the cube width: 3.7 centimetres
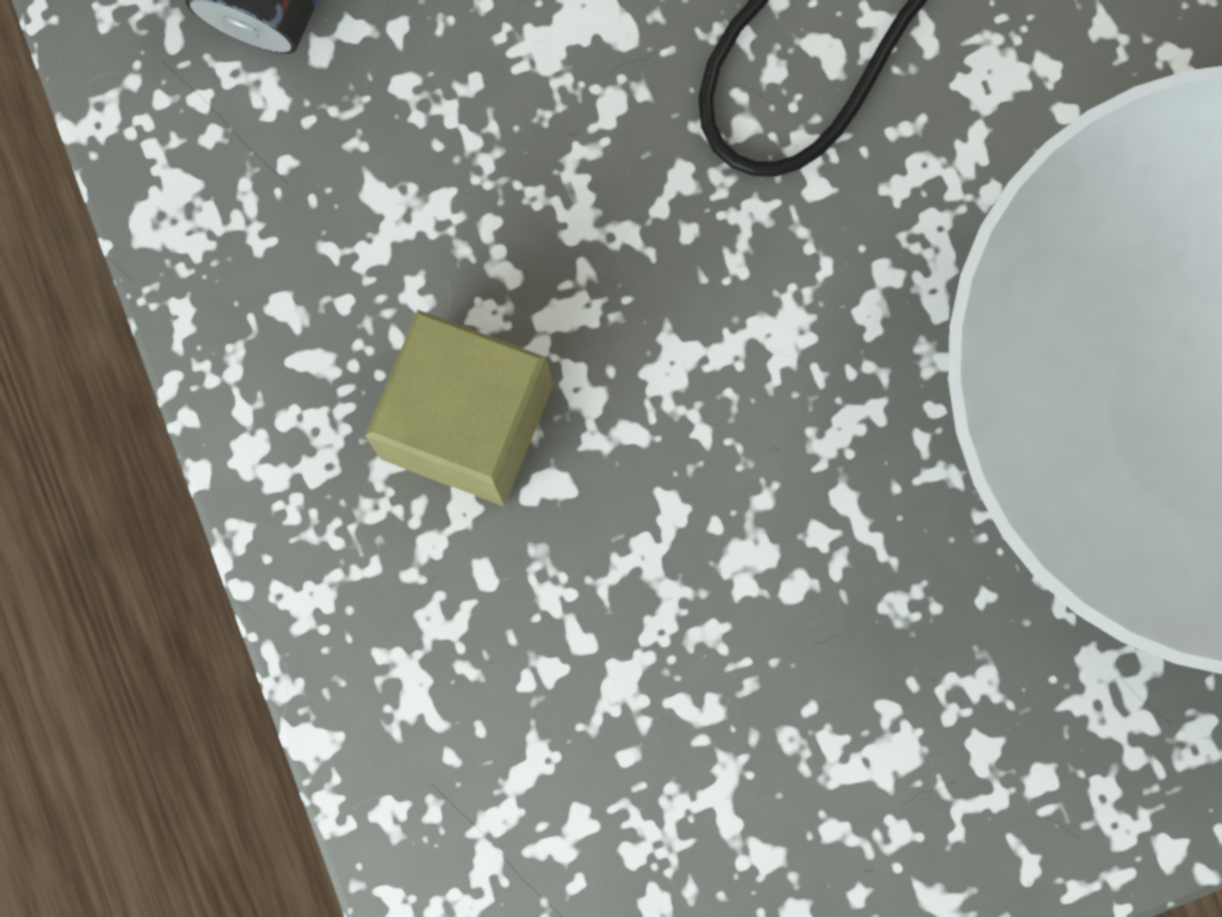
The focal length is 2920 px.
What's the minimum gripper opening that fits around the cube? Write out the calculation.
True span = 3.7 cm (from the question)
So the width is 3.7 cm.
